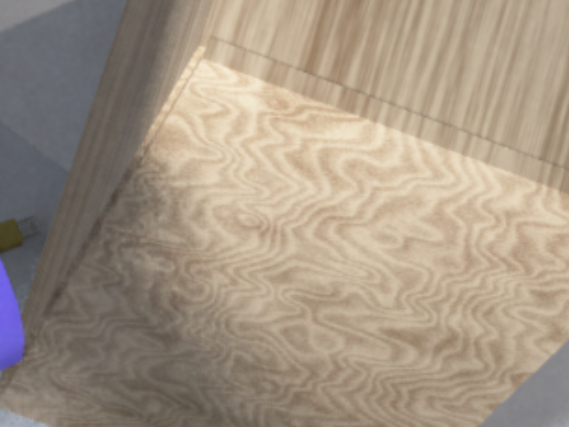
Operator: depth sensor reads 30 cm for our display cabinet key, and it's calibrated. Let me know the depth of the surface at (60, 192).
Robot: 241 cm
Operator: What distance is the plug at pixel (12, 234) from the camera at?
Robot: 238 cm
